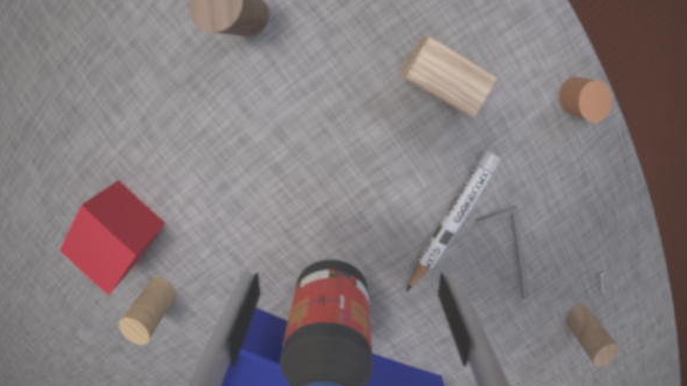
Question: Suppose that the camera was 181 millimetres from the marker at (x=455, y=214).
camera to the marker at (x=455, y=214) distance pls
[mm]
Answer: It's 181 millimetres away.

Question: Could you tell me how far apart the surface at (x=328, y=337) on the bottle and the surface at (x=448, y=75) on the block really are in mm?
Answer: 113 millimetres

